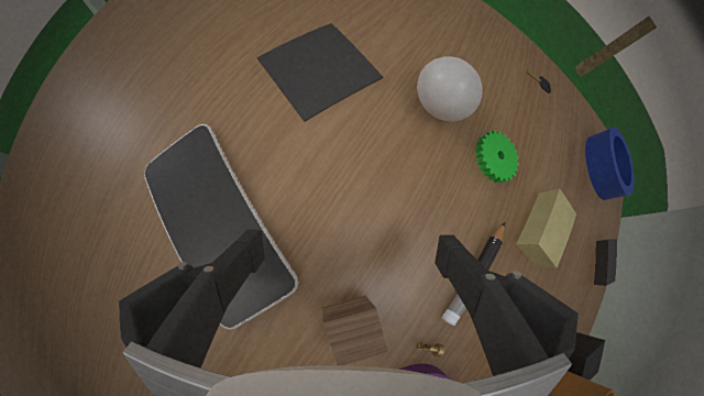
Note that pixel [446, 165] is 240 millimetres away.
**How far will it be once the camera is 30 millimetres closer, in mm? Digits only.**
210

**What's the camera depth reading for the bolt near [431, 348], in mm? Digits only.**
202

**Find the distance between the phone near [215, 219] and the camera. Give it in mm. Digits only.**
193

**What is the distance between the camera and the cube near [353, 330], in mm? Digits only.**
167

